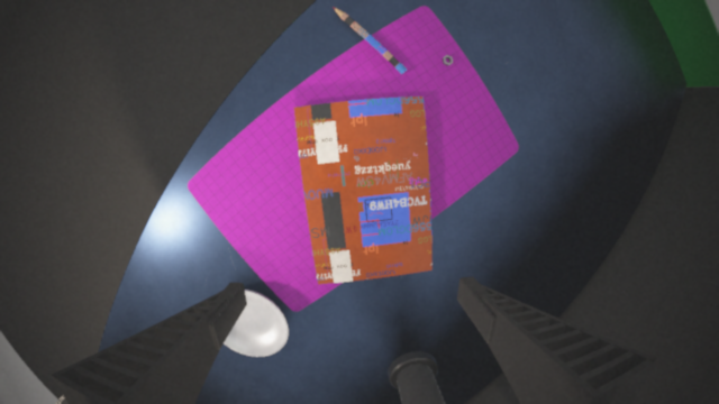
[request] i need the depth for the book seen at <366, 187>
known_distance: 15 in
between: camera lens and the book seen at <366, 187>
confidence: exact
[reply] 15 in
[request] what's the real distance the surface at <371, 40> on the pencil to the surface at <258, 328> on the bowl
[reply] 18.7 in
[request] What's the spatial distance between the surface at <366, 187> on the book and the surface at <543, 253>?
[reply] 13.8 in
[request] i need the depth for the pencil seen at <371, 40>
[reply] 13.5 in
